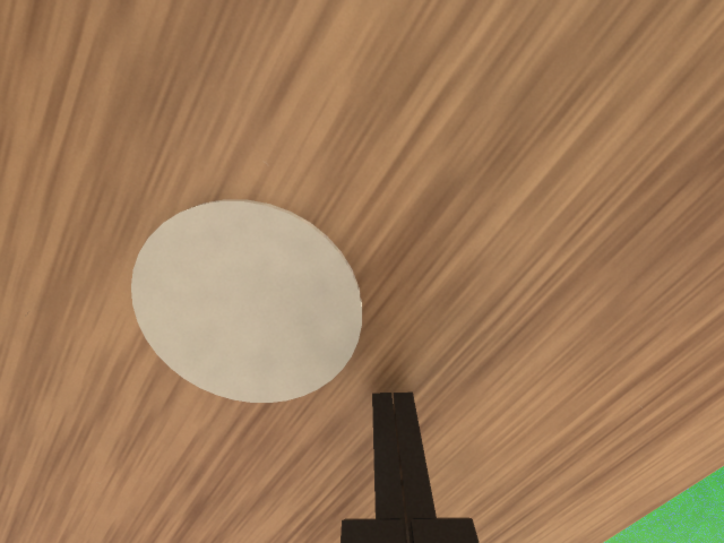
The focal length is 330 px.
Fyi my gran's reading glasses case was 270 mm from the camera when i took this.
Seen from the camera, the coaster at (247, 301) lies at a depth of 146 mm.
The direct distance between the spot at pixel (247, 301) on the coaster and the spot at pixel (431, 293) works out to 82 mm.
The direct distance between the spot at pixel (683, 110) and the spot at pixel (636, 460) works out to 185 mm.
